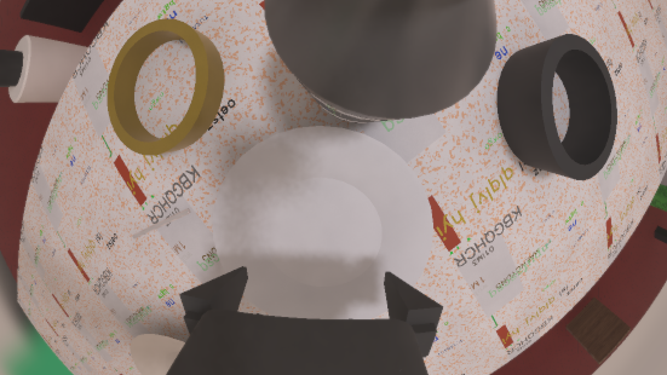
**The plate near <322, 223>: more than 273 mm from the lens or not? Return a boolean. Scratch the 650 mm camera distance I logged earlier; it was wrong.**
false

